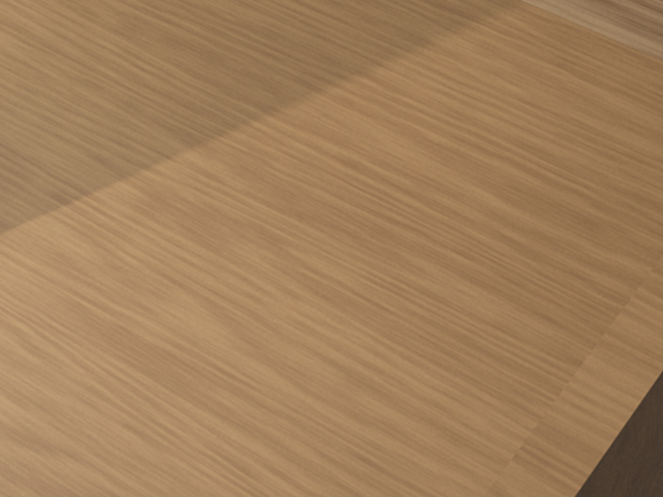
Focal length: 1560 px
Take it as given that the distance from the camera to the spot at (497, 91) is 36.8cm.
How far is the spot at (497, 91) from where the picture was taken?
36.8cm

